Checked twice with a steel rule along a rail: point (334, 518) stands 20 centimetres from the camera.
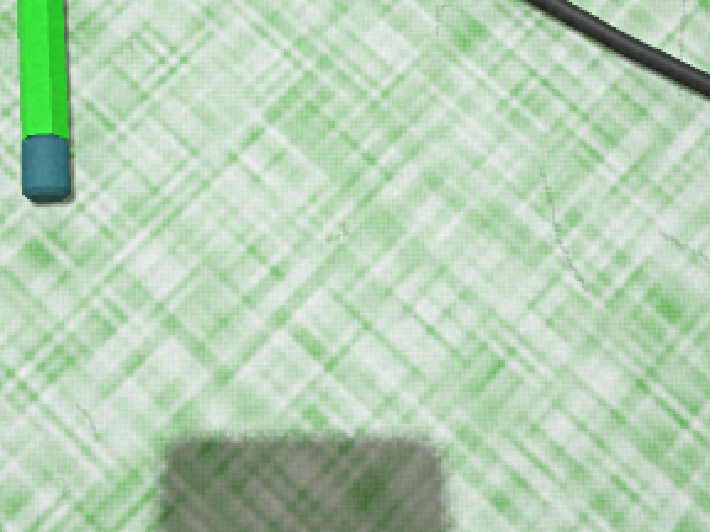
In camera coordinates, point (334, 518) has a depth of 20 centimetres.
